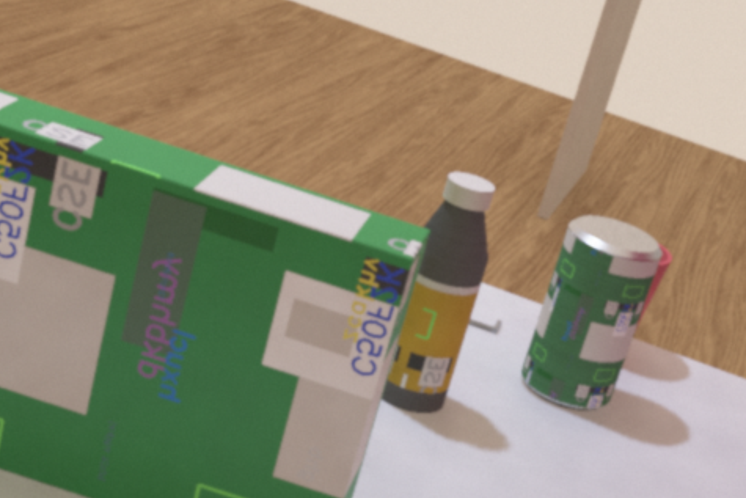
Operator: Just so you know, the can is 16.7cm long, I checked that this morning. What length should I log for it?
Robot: 16.7cm.
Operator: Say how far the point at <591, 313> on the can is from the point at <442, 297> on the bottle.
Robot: 15.5cm
